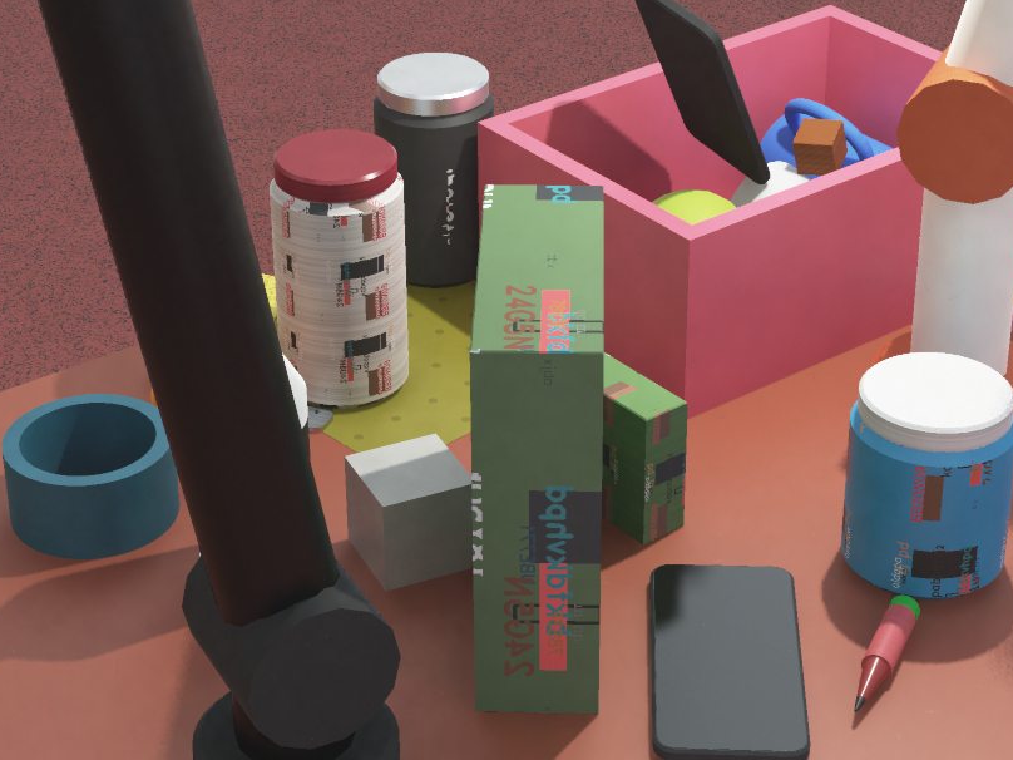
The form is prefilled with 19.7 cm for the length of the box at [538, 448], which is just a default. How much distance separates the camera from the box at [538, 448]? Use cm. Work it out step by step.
Physical span: about 26.4 cm
Edges: (537, 186), (537, 711)
Apparent span = 711 - 186 = 525 px
Focal length: about 2500 px
Depth = focal length * physical span / apparent span = 2500 * 26.4 / 525 = 125.7 cm
